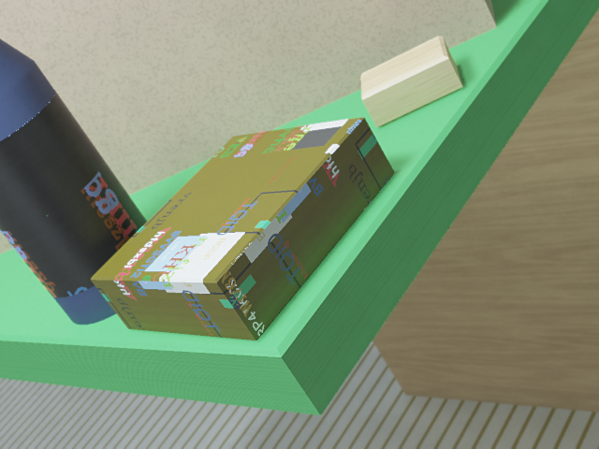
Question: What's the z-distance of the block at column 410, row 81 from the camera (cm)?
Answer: 38.8

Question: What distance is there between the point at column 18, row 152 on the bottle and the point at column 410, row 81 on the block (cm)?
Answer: 15.4

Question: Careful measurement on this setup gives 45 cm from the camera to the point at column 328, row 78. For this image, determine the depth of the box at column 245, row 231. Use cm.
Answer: 32

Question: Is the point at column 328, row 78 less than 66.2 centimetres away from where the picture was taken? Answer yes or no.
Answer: yes

